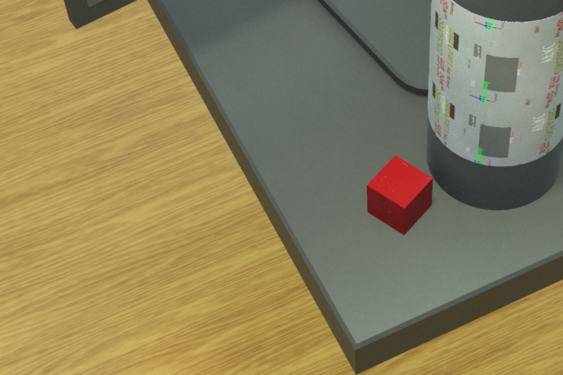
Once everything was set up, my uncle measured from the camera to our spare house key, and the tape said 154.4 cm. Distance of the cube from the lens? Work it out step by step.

Physical size ≈ 3.4 cm
Edge pixels: (374, 178), (425, 211)
Size in pixels = sqrt((425 - 374)^2 + (211 - 178)^2) = 61 px
Focal length ≈ 1320 px
Distance from the camera = focal length * physical size / size in pixels = 1320 * 3.4 / 61 = 73.6 cm
